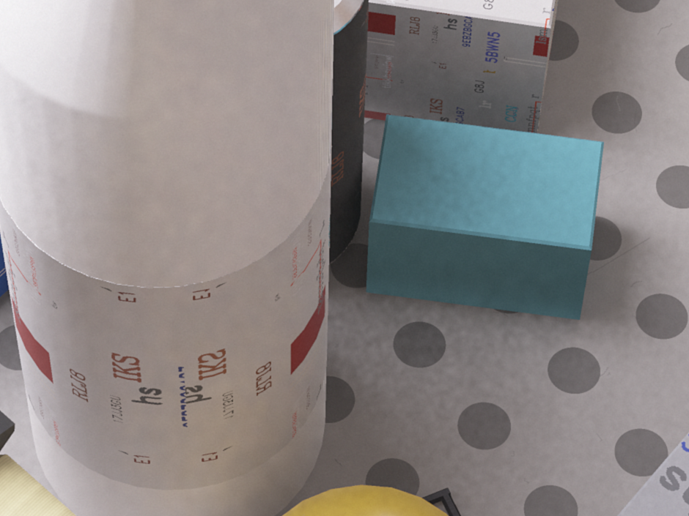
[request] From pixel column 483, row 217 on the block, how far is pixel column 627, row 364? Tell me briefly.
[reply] Straight line: 68 mm.
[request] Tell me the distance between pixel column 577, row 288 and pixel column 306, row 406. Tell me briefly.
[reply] Roughly 103 mm.
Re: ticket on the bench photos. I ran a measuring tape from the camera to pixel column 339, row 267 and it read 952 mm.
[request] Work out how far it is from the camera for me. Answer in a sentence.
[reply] I'll go with the given 952 mm.
